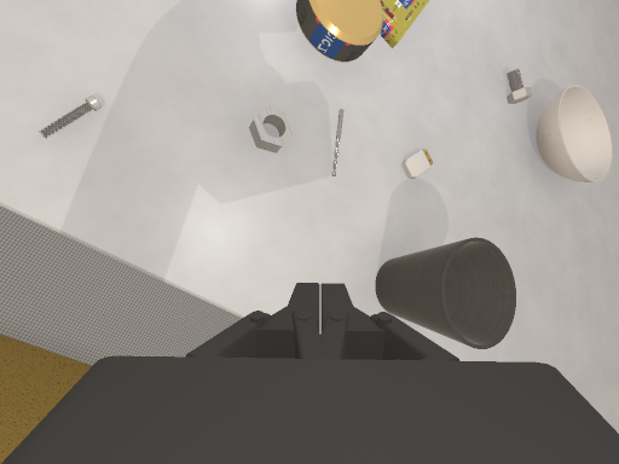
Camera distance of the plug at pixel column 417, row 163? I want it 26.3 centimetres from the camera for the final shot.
33.5 centimetres
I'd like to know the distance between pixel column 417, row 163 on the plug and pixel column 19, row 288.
106.3 centimetres
